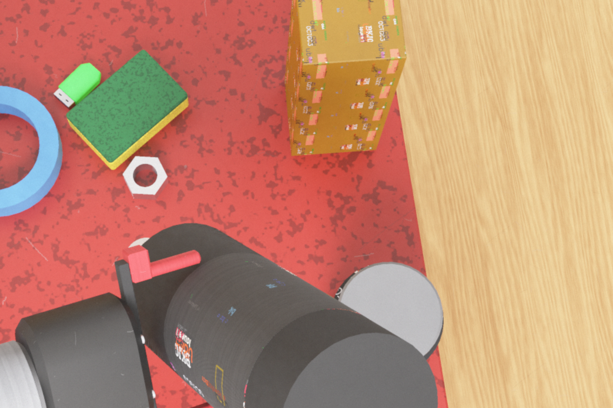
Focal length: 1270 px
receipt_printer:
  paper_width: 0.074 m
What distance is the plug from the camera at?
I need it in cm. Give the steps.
Actual size ≈ 4.1 cm
Edge pixels: (61, 102), (95, 68)
Size in the image = sqrt((95 - 61)^2 + (102 - 68)^2) = 48 px
Depth = focal length * actual size / size in the image = 1270 * 4.1 / 48 = 108.5 cm
